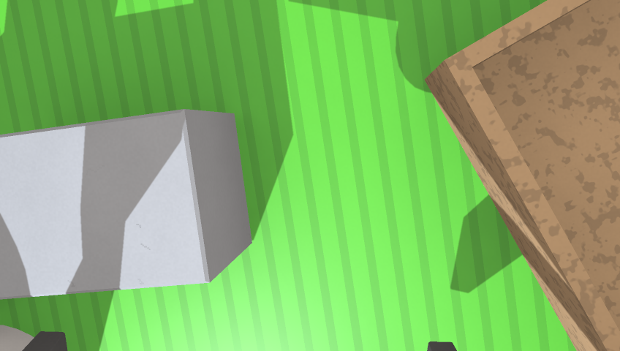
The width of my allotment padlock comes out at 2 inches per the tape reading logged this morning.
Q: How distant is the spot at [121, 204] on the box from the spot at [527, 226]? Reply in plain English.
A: roughly 4 inches
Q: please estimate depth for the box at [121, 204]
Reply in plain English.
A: 5 inches or so.
